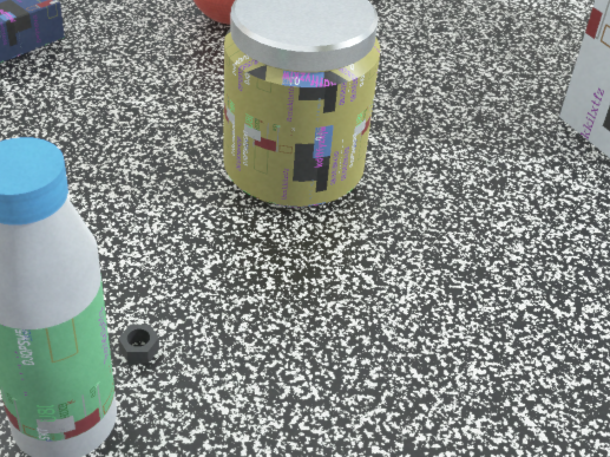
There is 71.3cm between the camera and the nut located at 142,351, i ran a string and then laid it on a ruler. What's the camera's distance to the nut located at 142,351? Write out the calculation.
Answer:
Depth ≈ 71.3 cm (your figure)
Answer: 71.3 cm
